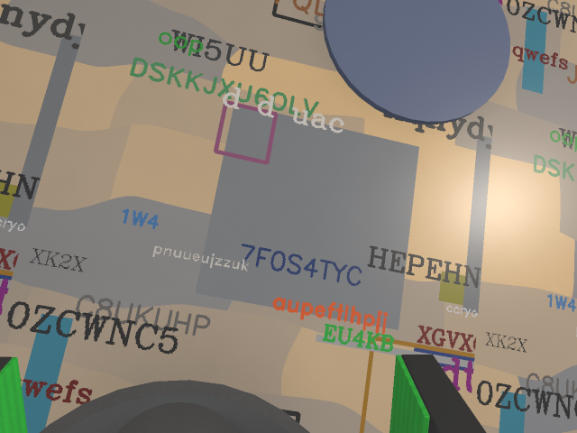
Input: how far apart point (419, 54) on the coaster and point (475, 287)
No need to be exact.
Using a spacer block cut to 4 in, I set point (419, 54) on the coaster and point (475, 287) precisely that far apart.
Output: 4 in
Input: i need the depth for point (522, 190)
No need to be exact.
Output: 9 in
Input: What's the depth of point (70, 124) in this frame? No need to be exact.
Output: 8 in
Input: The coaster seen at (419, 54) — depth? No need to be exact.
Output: 9 in
